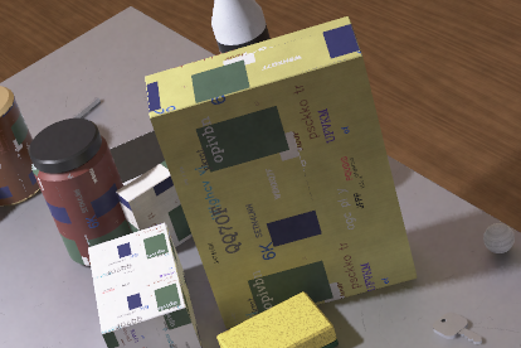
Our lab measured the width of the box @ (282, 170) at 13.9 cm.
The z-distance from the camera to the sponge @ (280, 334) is 99 cm.
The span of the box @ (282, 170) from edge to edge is 13.9 cm.
